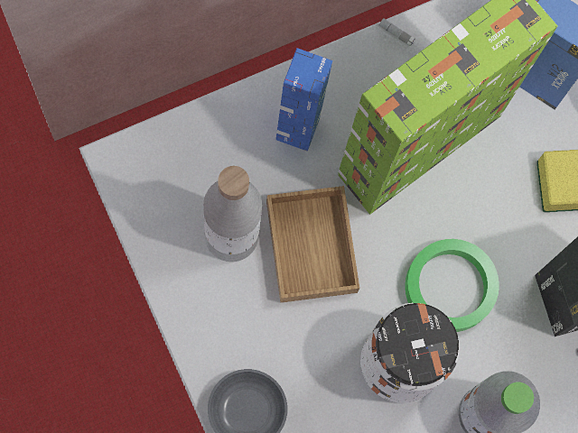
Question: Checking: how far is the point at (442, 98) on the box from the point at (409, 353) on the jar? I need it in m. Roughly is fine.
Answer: 0.3 m

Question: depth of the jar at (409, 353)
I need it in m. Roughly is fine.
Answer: 1.4 m

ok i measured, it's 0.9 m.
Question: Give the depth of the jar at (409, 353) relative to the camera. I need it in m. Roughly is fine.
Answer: 0.9 m

